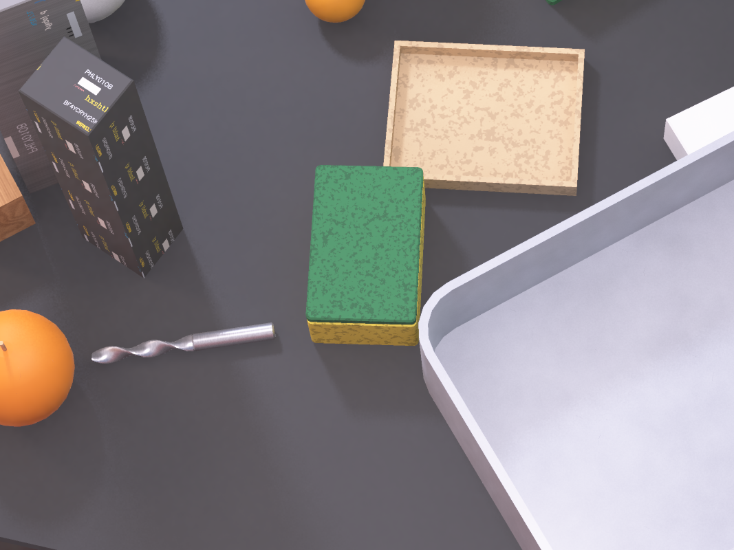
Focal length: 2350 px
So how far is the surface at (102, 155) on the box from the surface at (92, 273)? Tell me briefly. I get 0.17 m.
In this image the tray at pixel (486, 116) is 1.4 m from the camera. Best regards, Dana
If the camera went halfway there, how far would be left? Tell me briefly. That comes to 0.7 m.
